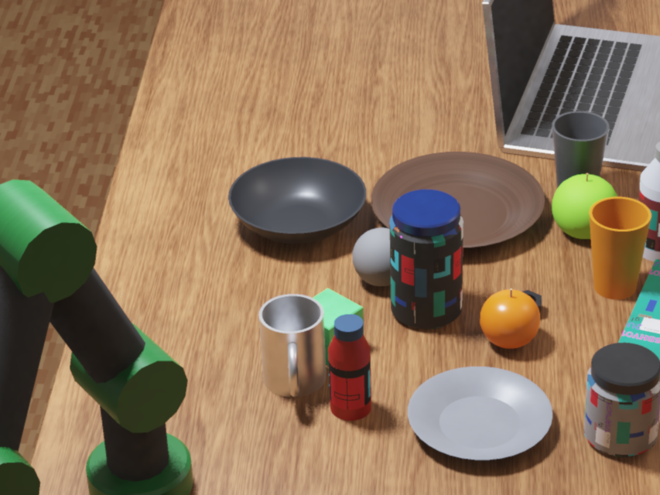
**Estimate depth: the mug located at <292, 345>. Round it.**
Approx. 7ft

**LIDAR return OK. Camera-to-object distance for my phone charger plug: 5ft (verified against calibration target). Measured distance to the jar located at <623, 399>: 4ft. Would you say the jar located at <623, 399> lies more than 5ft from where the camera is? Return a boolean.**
False

